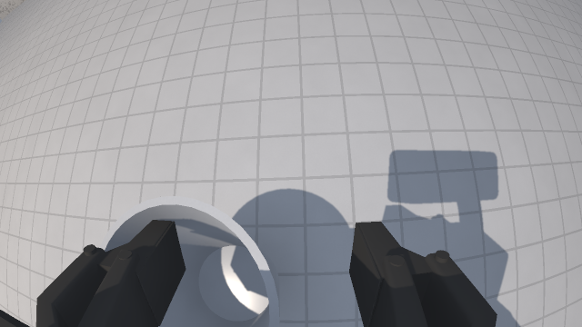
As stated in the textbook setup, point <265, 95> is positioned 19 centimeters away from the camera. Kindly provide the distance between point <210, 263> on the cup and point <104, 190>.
I get 11 centimeters.

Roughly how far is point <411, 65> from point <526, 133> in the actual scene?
It comes to 11.1 centimeters.

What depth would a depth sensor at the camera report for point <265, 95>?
19 centimeters from the camera.

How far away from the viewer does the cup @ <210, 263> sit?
The camera is 15.2 centimeters from the cup @ <210, 263>.

